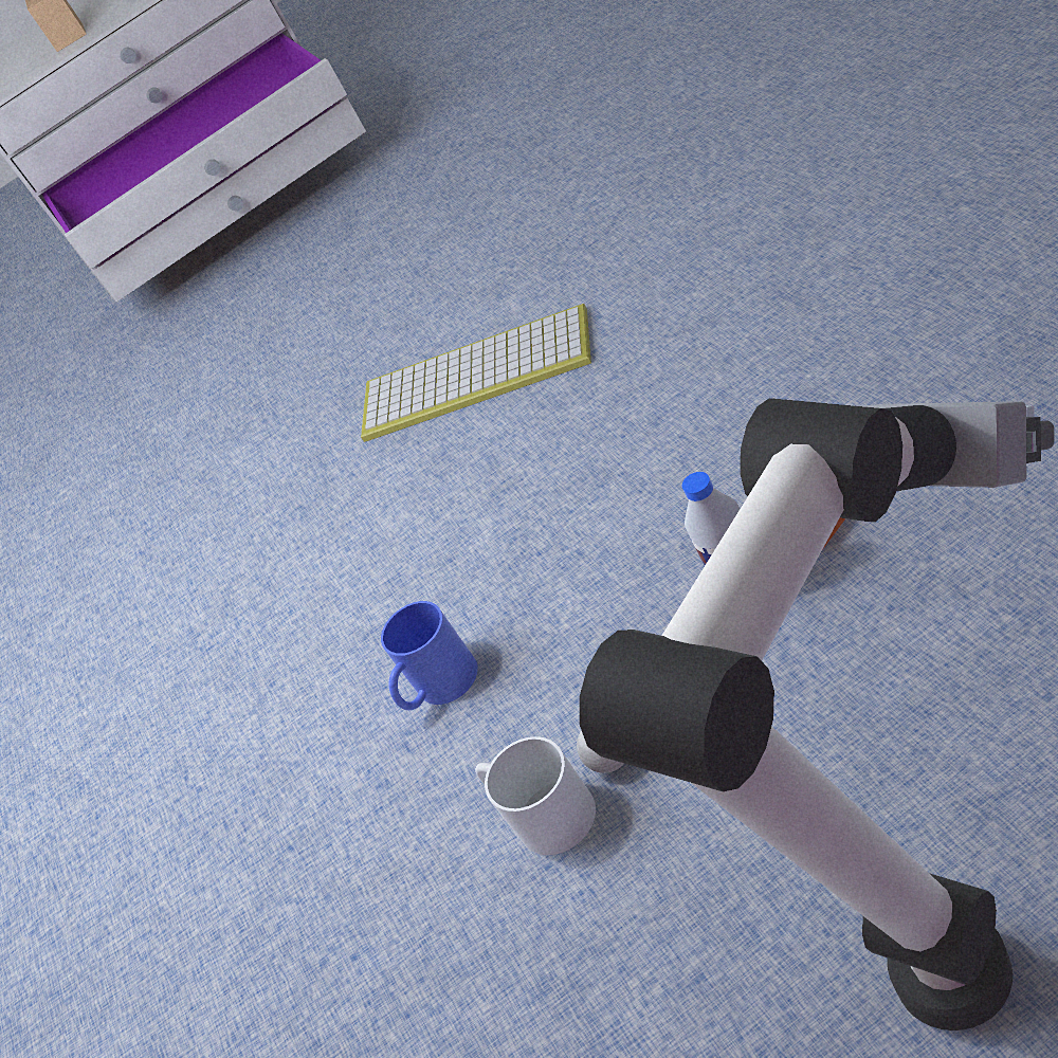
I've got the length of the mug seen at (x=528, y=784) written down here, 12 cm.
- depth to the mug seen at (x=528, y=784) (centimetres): 150
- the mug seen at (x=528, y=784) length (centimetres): 12
